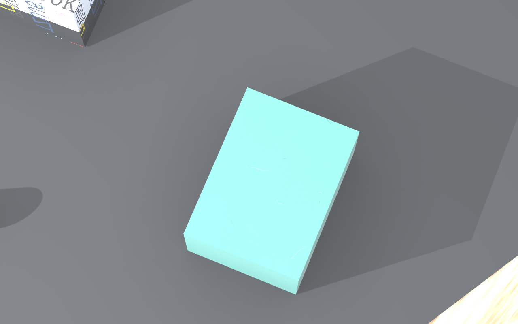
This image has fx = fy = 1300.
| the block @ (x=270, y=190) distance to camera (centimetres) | 51.1 |
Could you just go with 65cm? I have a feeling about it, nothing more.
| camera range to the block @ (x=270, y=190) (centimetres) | 51.1 |
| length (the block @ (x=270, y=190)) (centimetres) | 7 |
